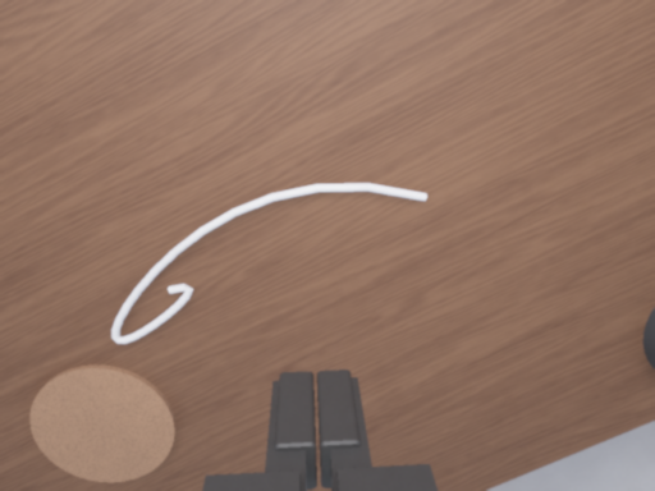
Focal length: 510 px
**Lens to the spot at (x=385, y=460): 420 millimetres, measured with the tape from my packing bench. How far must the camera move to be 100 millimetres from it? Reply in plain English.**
That comes to 320 millimetres.

